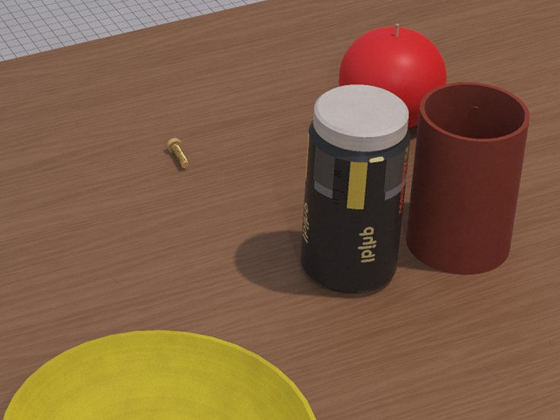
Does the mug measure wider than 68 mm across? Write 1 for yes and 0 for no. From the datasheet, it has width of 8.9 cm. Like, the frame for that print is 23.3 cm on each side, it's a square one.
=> 1.
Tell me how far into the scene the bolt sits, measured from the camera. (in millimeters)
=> 1621
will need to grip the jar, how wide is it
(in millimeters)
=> 81
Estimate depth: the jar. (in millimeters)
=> 1385
